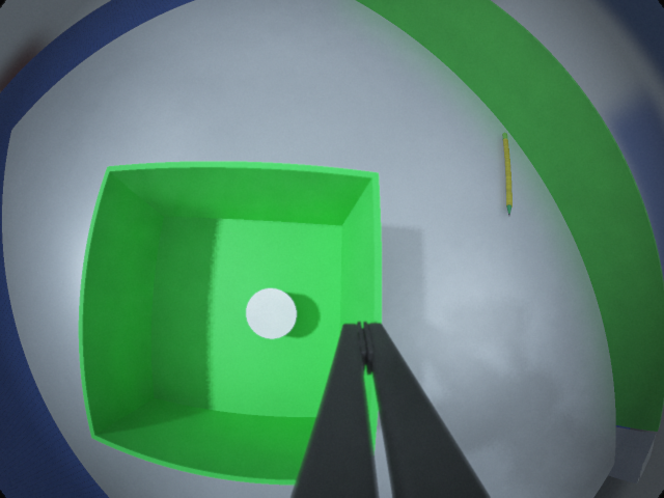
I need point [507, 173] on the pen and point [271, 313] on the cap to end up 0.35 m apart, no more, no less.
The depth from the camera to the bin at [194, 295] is 0.161 m.
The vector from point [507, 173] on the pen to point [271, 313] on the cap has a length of 0.279 m.
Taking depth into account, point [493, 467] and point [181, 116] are 0.484 m apart.
